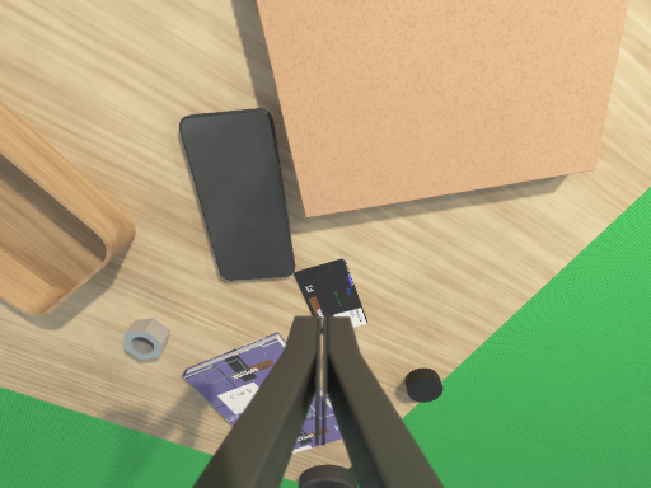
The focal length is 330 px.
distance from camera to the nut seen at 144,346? Somewhere near 36.2 cm.
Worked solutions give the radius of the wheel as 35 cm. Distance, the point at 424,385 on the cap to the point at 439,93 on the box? That's roughly 30.7 cm.
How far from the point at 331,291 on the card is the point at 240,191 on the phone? About 13.4 cm apart.
